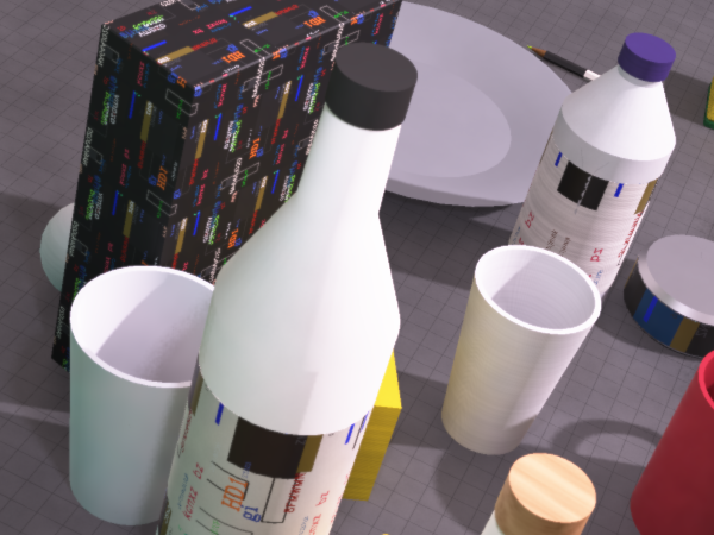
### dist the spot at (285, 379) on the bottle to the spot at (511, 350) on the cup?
220mm

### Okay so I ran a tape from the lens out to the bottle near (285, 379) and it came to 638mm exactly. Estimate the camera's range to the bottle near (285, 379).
638mm

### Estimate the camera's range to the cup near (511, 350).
843mm

